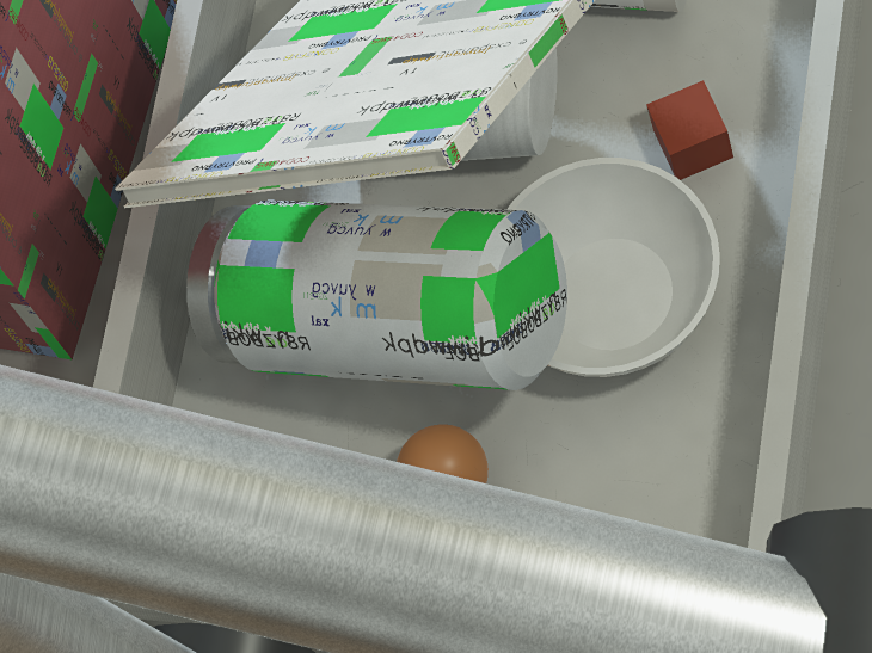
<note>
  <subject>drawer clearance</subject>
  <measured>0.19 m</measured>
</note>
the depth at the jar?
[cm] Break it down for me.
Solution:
Actual span ≈ 16.5 cm
Edge pixels: (187, 279), (566, 303)
Span in pixels = √((566 − 187)² + (303 − 279)²) = 380 px
Focal length ≈ 3130 px
Depth = focal length × actual span ÷ span in pixels = 3130 × 16.5 ÷ 380 = 135.9 cm
